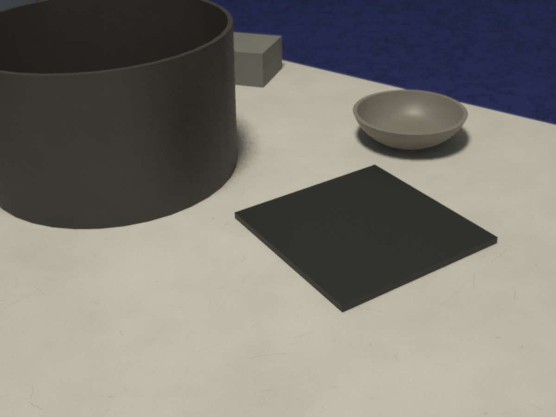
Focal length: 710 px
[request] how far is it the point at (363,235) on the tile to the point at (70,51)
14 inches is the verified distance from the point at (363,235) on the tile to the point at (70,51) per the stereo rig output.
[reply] 14 inches
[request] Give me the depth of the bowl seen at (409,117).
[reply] about 27.6 inches
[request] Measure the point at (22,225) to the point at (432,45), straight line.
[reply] about 164.8 inches
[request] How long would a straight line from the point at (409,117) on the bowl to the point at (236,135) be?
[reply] about 7.2 inches
